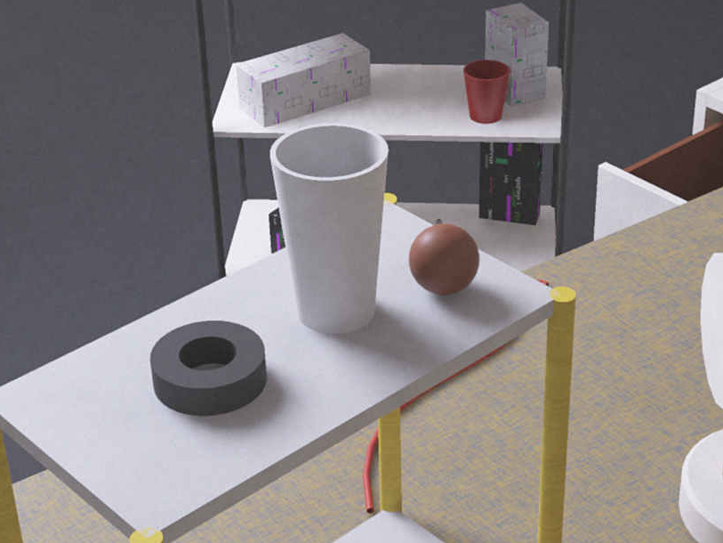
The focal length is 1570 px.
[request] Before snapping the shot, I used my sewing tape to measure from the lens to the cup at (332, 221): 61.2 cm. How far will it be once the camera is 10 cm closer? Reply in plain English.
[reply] Going by the figure you gave, it's 51.2 cm.
